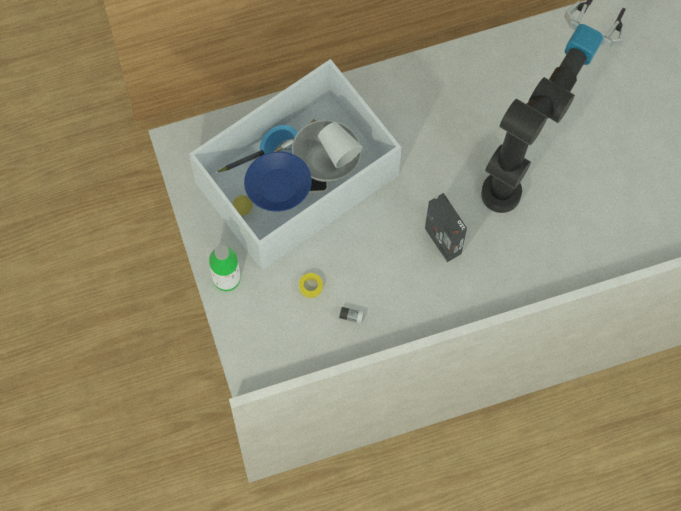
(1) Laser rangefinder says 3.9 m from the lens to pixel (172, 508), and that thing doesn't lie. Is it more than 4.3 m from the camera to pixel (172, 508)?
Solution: No
